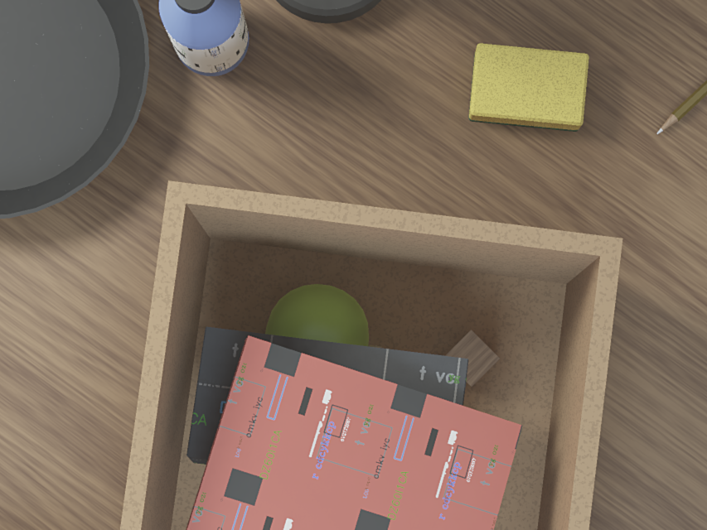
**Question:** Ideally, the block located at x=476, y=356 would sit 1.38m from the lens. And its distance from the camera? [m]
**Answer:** 1.49

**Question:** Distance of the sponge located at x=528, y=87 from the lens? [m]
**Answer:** 1.51

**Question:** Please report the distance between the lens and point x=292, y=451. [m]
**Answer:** 1.35

